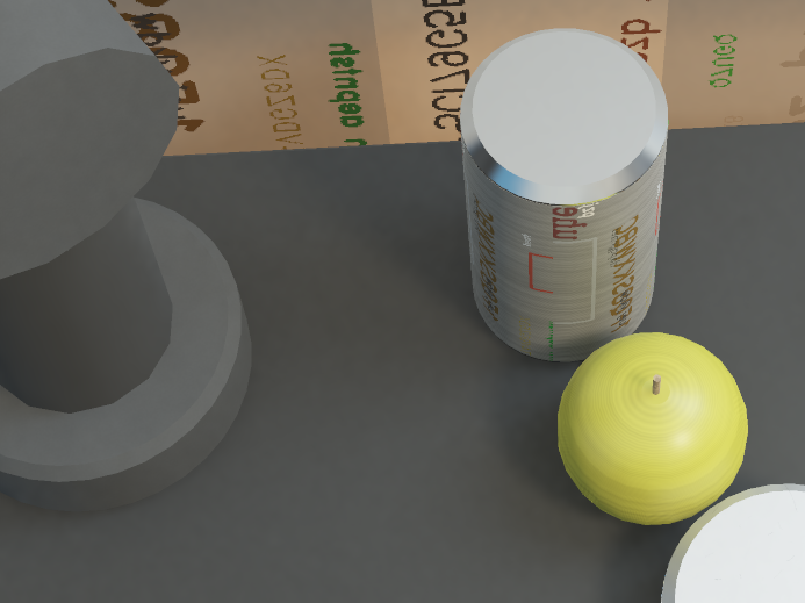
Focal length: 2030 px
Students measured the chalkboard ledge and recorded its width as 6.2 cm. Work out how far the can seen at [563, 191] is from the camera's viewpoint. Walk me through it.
True span: about 6.3 cm
Edges: (466, 195), (661, 195)
Apparent span = 661 - 466 = 195 px
Depth = focal length * true span / apparent span = 2030 * 6.3 / 195 = 65.6 cm
